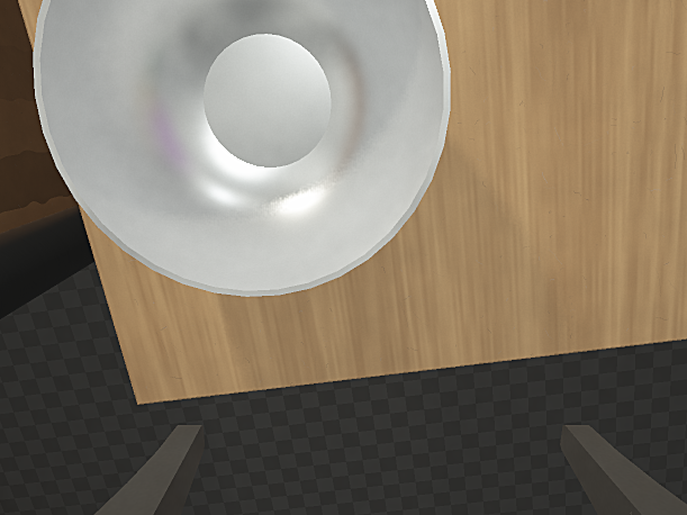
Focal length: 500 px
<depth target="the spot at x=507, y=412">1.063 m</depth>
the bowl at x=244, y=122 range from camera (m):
0.284
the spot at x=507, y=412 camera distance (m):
1.063
